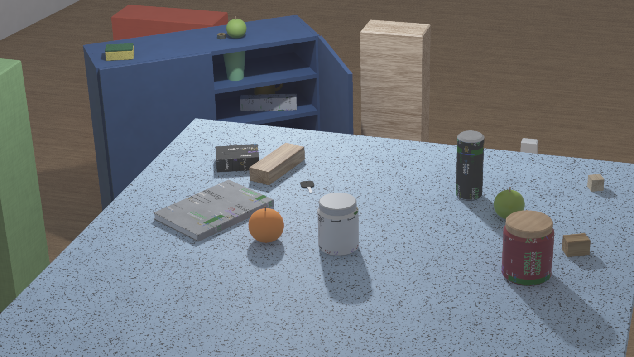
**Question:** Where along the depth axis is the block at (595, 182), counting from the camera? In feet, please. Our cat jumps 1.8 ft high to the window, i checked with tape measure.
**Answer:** 8 ft.

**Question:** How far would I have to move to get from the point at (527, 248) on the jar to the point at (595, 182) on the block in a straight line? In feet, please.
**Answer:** 1.4 ft.

